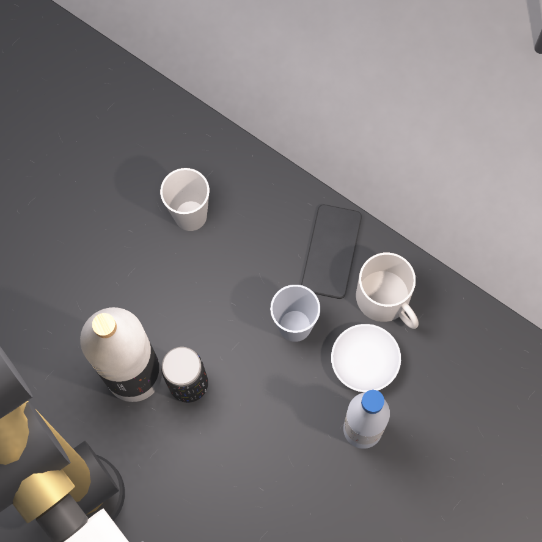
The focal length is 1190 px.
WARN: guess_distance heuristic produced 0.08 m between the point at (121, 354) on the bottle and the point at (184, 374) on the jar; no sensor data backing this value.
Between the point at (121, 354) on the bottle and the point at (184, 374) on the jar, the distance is 0.15 m.
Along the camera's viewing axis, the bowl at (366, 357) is 1.84 m out.
